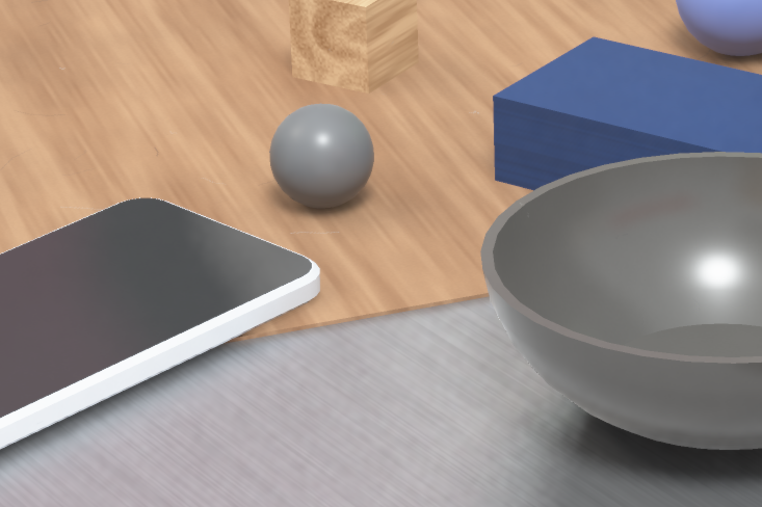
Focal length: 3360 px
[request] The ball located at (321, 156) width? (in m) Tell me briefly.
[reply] Maybe 0.029 metres.
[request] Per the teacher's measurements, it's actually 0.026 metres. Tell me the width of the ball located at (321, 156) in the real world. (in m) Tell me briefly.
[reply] That's given as 0.026 metres.
